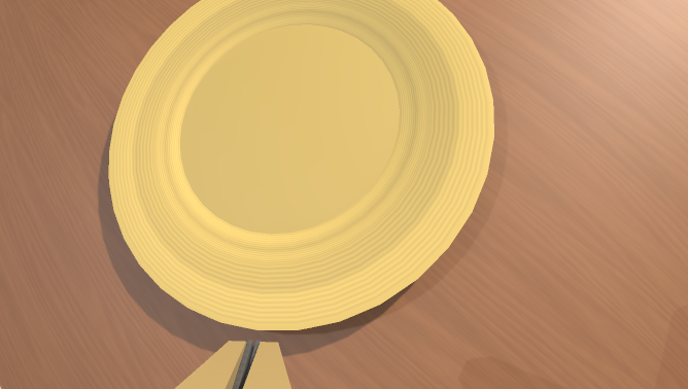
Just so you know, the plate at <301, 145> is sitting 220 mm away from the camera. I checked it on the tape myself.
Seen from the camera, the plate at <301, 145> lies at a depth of 220 mm.
